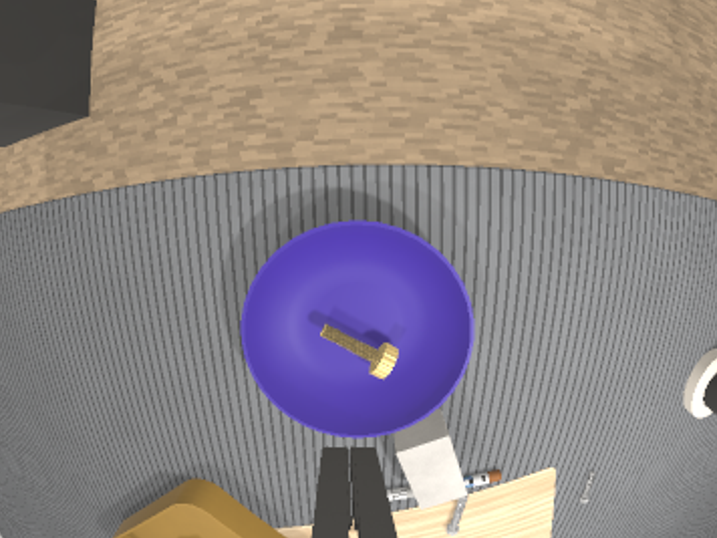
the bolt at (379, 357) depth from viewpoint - 0.298 m
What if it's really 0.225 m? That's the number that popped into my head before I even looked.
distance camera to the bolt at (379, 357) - 0.298 m
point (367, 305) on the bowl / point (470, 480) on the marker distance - 0.225 m
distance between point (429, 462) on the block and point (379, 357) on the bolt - 0.108 m
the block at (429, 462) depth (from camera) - 0.297 m
